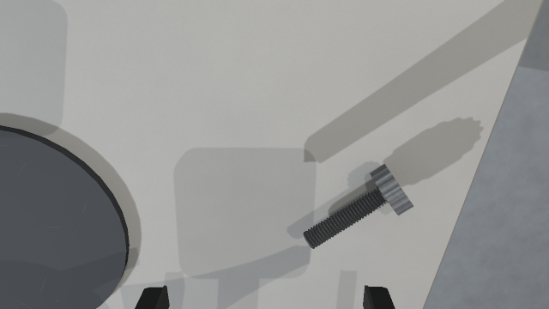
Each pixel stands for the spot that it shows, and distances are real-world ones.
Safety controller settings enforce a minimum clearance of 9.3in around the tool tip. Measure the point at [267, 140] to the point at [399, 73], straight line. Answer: 2.2in
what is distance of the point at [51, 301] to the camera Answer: 6.9in
